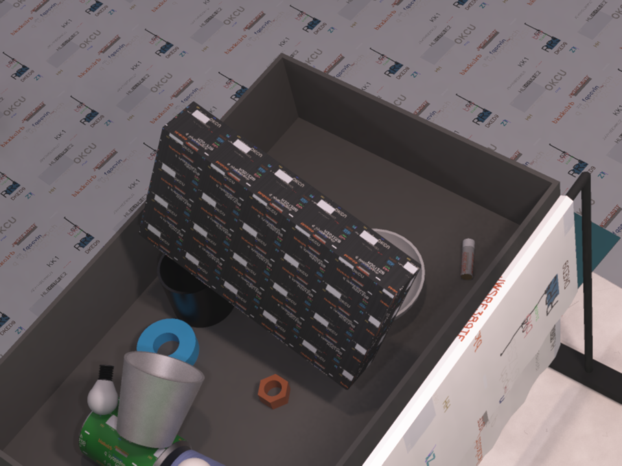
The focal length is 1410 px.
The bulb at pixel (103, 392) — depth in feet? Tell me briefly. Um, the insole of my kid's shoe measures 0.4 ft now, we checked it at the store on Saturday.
Around 5 ft.

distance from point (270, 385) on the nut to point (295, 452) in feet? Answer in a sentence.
I'd say 0.3 ft.

